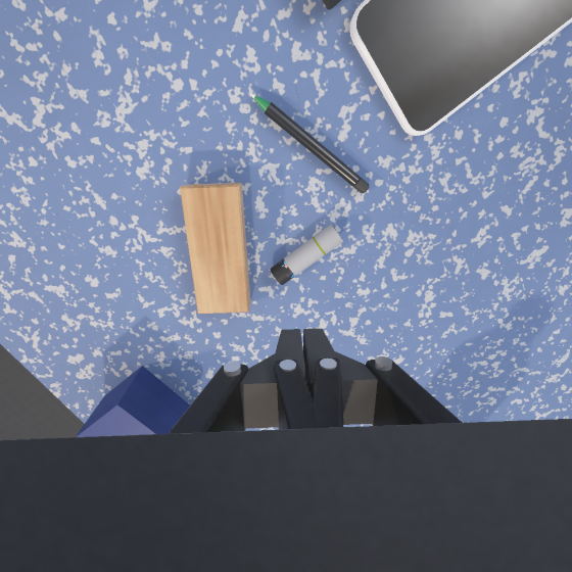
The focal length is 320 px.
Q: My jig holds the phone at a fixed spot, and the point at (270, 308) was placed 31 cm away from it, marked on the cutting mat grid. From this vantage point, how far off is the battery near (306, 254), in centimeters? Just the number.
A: 27.2
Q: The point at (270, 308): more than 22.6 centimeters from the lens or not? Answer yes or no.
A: Yes
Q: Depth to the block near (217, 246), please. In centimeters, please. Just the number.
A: 26.1
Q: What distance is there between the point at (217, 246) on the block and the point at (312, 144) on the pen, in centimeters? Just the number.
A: 10.9
